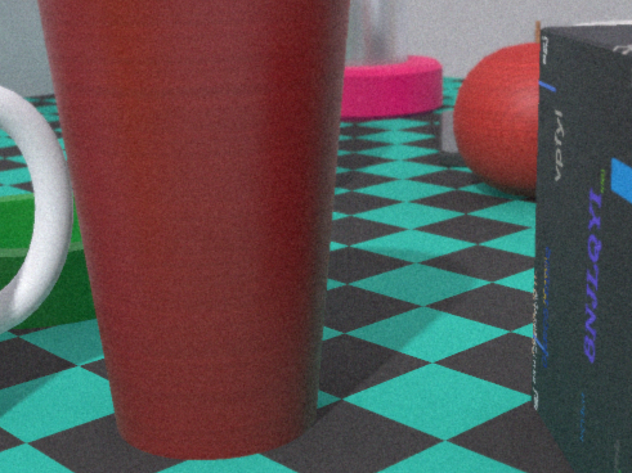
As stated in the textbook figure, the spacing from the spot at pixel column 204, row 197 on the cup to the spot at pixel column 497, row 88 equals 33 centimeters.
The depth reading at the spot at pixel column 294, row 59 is 28.3 centimeters.
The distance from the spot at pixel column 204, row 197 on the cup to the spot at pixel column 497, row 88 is 33 centimeters.
